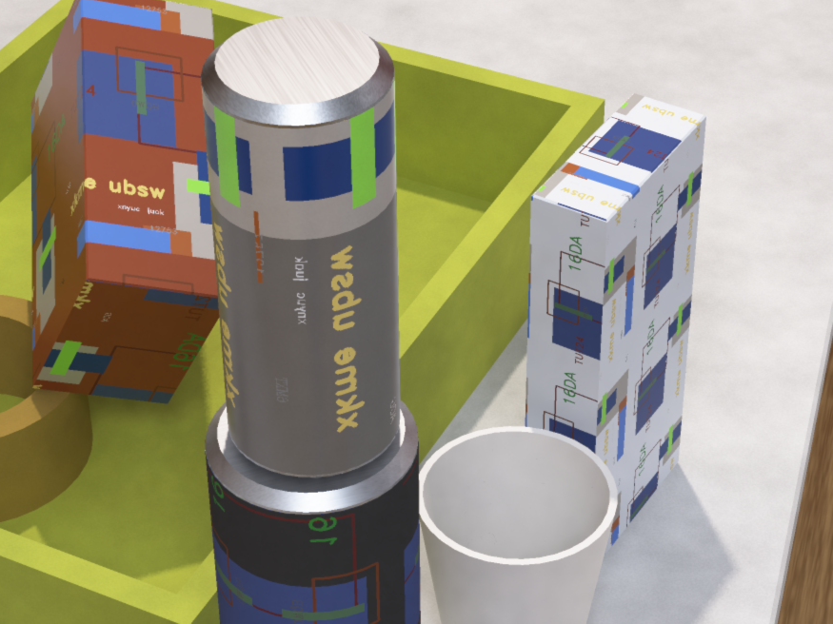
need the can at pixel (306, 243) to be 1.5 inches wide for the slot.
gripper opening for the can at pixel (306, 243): 2 inches
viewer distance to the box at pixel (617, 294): 35.3 inches
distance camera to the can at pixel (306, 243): 24.7 inches
